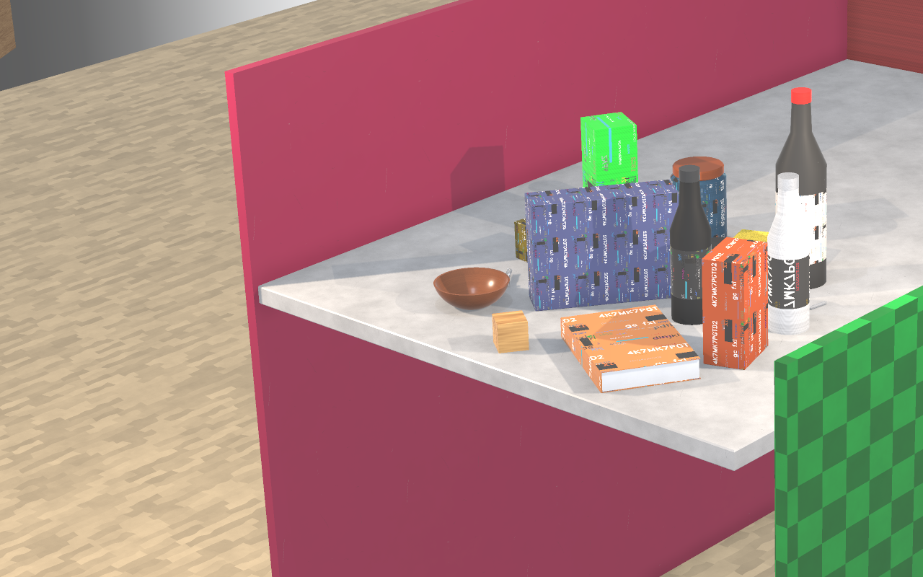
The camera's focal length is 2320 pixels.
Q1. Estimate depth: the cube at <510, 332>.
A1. About 10.9 feet.

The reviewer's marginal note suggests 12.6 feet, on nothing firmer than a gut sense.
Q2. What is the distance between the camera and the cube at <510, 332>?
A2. About 10.9 feet.

